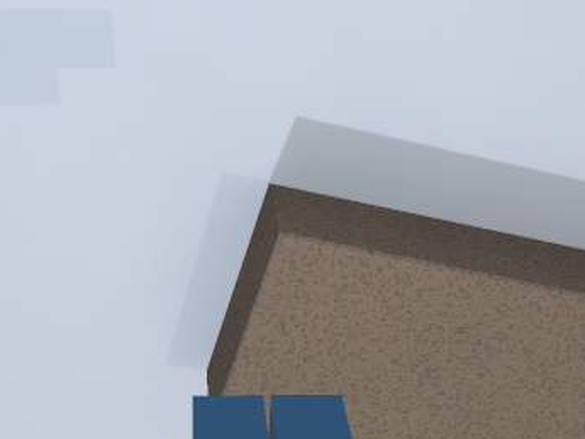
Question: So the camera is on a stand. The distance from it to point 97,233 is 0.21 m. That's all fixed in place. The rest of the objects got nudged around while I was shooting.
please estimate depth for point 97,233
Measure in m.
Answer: 0.21

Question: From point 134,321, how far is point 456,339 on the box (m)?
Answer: 0.1

